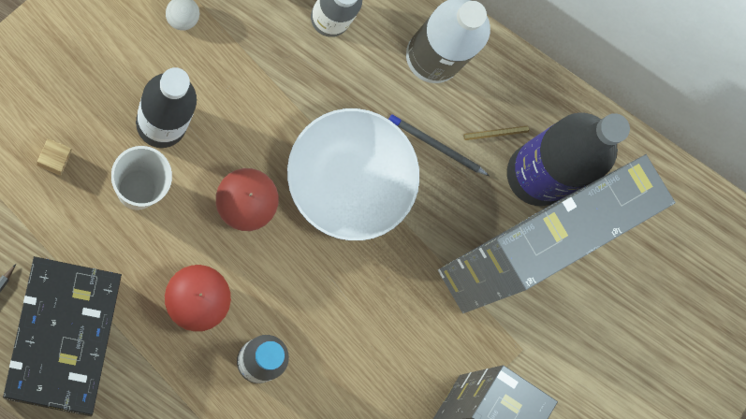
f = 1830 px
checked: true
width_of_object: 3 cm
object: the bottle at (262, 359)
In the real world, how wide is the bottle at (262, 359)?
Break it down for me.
Real size = 3.0 cm (given)
Answer: 3.0 cm
